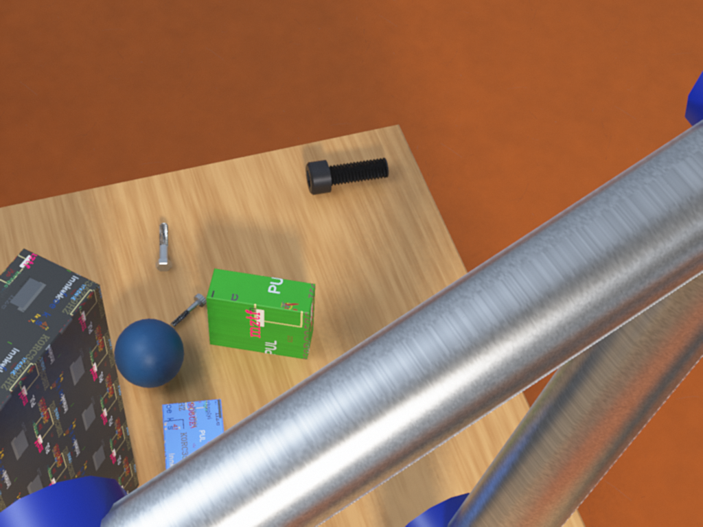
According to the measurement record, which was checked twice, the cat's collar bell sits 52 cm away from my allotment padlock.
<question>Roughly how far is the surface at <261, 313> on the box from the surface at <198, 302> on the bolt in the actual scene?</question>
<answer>8.9 cm</answer>
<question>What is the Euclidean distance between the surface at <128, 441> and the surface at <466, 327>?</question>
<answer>49.9 cm</answer>
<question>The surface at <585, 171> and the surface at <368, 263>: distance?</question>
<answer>139 cm</answer>
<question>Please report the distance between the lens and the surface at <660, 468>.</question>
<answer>203.4 cm</answer>
